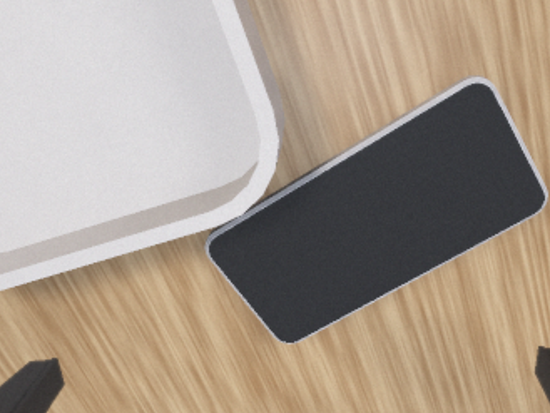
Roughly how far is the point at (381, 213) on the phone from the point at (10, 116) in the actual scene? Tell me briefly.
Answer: Close to 6.4 inches.
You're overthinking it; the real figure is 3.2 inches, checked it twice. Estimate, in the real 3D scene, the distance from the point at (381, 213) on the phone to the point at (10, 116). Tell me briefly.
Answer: I get 3.2 inches.
